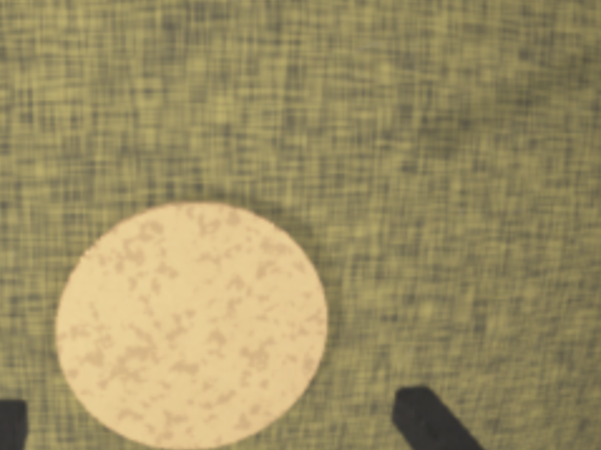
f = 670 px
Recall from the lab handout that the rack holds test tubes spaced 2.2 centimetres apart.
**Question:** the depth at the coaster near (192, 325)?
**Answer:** 21.4 centimetres

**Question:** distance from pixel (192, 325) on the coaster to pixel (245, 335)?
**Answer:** 1.8 centimetres

